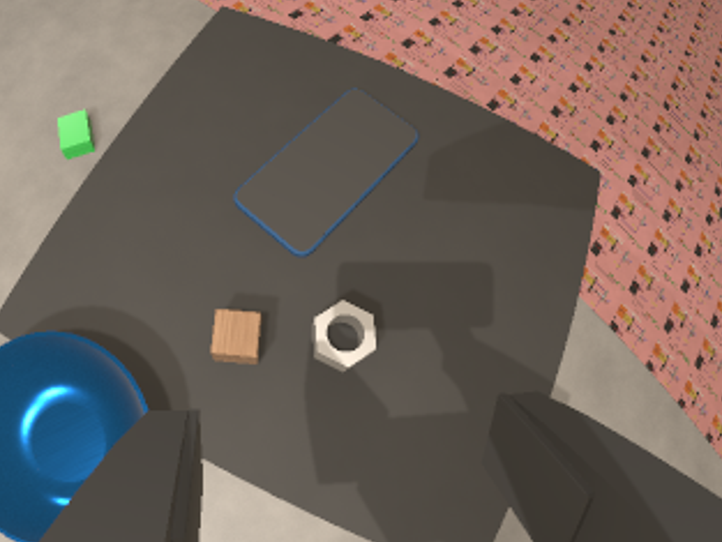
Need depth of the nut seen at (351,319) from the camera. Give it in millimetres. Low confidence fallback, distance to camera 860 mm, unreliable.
338

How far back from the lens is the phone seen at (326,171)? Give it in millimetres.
379

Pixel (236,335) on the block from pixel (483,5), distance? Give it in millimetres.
1768

